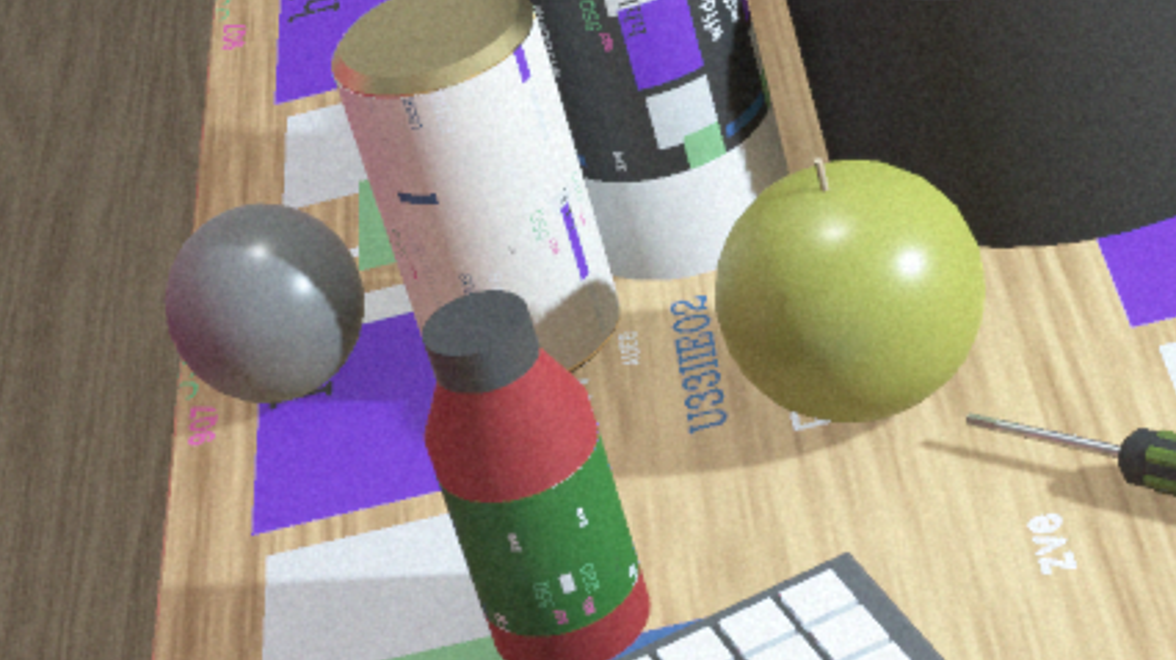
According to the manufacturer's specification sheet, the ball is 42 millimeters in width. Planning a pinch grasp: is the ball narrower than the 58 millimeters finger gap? yes
